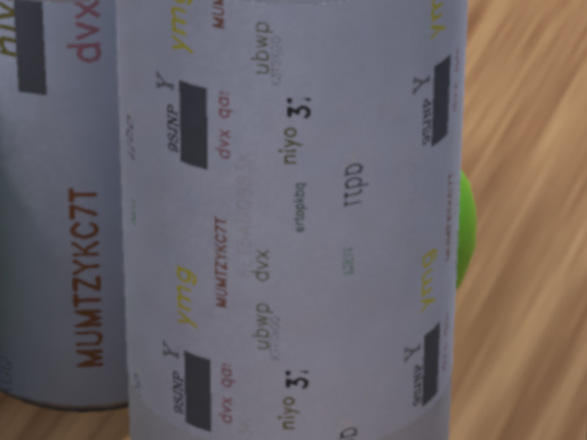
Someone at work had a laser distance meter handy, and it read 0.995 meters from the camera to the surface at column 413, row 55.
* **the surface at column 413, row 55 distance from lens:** 0.995 meters
